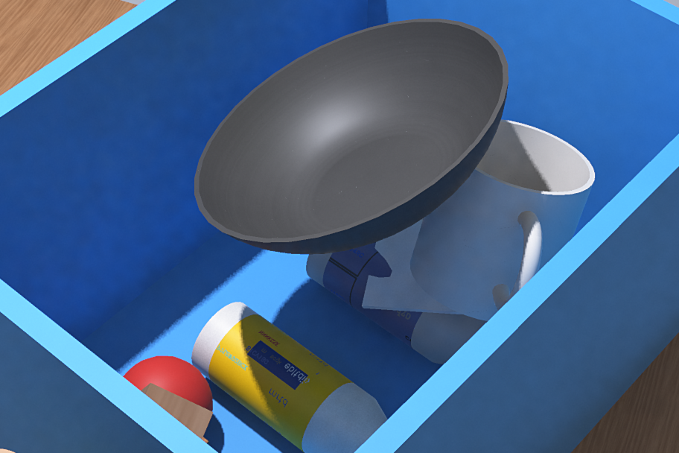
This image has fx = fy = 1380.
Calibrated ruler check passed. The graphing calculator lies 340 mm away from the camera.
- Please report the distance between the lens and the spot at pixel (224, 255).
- 949 mm.
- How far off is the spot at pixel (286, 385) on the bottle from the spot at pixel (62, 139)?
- 195 mm.
